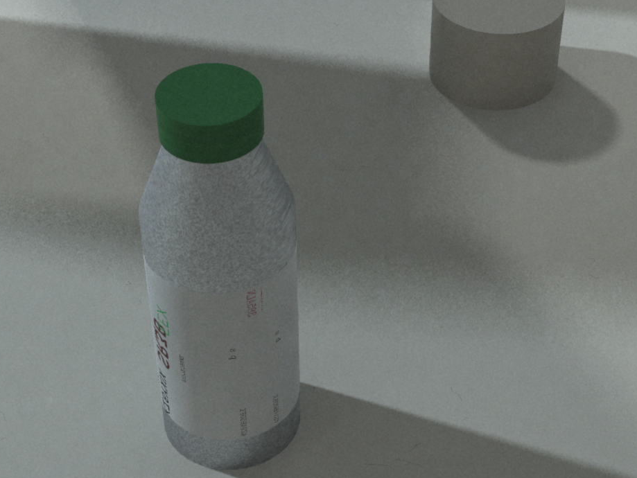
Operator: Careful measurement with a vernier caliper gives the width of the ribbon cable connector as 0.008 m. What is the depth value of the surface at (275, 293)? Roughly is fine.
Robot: about 0.42 m
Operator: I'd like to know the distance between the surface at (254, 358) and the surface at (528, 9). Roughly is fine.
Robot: about 0.24 m
